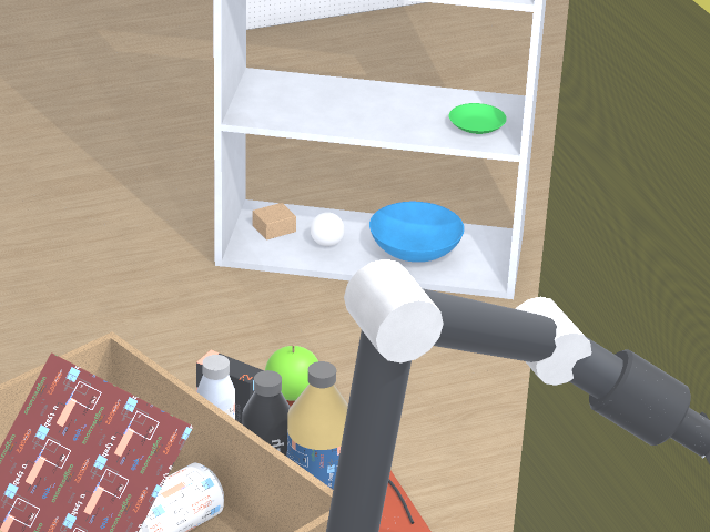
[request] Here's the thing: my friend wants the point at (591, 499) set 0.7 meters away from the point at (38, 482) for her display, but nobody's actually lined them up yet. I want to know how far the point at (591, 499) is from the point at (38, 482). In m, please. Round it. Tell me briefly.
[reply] Going straight from the point at (591, 499) to the point at (38, 482) covers 0.8 meters.
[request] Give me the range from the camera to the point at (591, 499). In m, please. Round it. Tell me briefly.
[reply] In camera coordinates, the point at (591, 499) has a depth of 2.4 meters.
